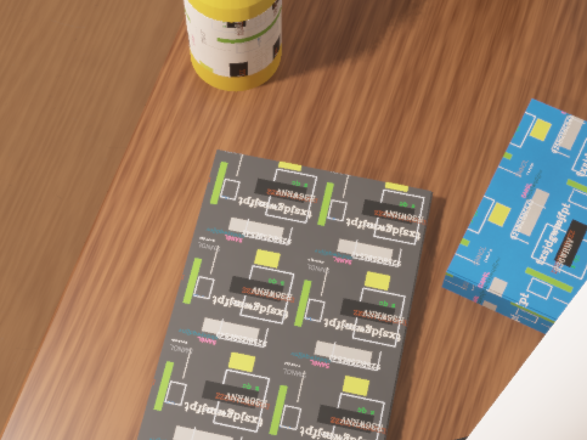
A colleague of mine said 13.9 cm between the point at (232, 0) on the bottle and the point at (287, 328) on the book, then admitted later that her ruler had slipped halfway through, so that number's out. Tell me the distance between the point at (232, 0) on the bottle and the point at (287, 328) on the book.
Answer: roughly 17.1 cm
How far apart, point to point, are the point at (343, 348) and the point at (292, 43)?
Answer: roughly 19.5 cm
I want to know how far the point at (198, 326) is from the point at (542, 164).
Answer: roughly 20.4 cm
